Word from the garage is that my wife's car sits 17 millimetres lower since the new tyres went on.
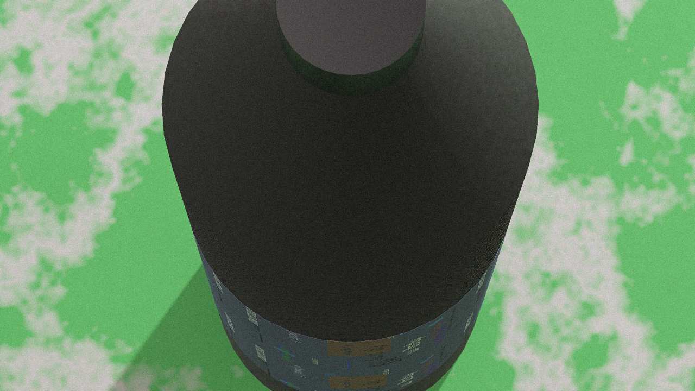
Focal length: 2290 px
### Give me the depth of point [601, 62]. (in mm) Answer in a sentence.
It's 778 millimetres away.

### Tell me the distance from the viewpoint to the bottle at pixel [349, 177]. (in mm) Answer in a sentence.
It's about 495 millimetres away.

